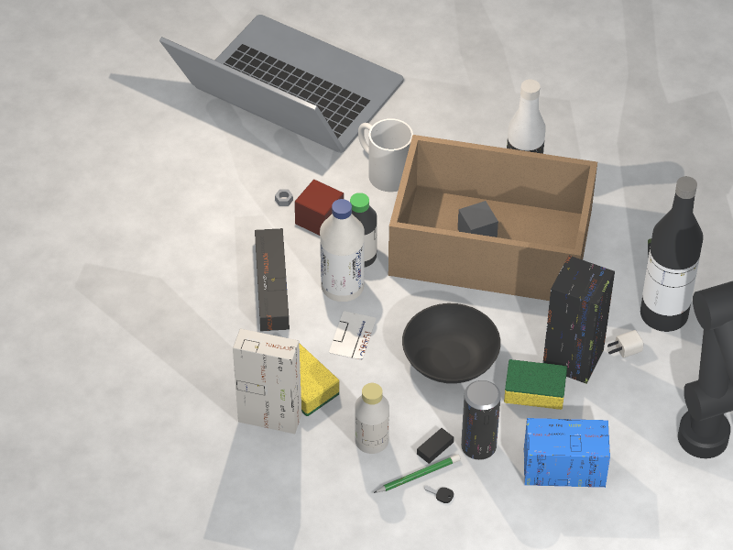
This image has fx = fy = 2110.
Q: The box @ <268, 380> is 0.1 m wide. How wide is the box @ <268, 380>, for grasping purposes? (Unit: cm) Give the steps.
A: True size ≈ 10.0 cm (from the question)
So the width is 10.0 cm.
